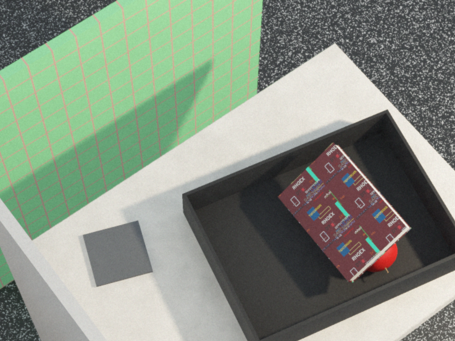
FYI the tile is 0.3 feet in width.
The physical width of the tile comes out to 0.3 feet.
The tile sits 5.9 feet from the camera.
